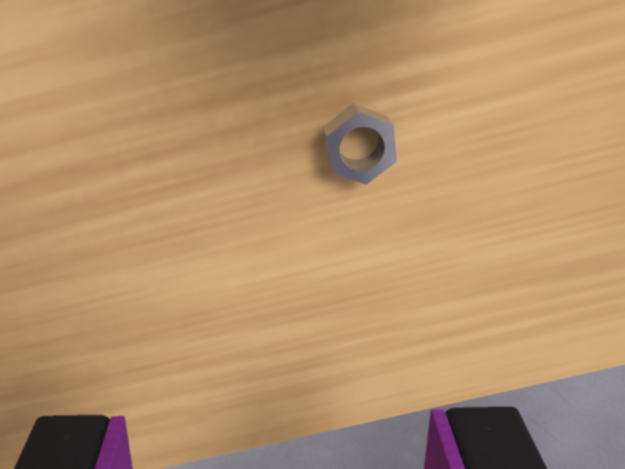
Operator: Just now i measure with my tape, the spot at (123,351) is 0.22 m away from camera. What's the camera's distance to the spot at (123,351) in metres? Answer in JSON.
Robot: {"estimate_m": 0.22}
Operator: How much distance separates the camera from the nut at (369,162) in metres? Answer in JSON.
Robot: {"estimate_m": 0.193}
